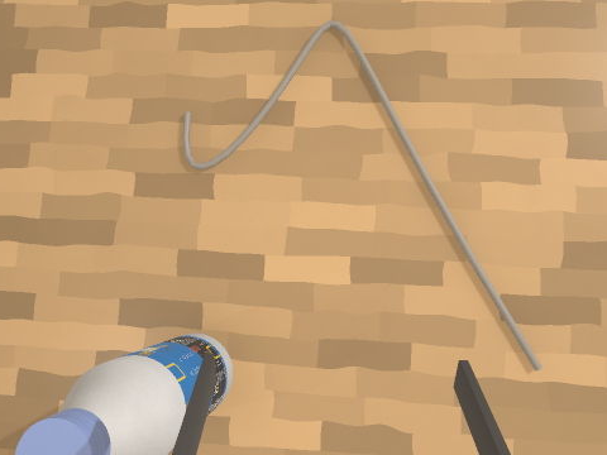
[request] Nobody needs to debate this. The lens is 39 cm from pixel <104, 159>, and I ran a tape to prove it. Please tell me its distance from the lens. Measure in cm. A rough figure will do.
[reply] 39 cm
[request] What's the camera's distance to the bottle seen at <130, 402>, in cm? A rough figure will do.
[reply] 23 cm
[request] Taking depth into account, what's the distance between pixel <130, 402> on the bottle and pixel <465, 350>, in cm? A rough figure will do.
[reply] 24 cm
